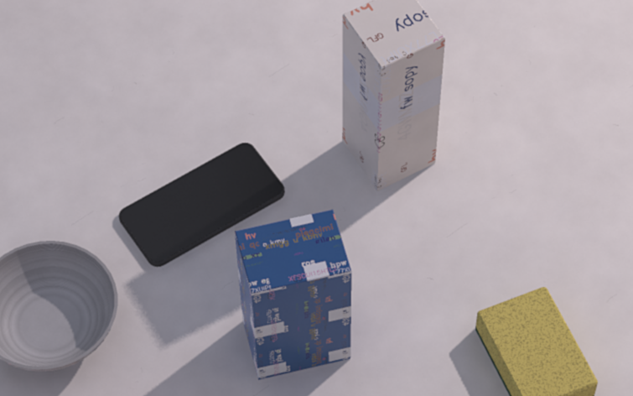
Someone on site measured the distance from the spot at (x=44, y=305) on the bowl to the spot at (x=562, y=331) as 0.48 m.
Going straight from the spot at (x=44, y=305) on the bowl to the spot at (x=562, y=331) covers 0.48 m.
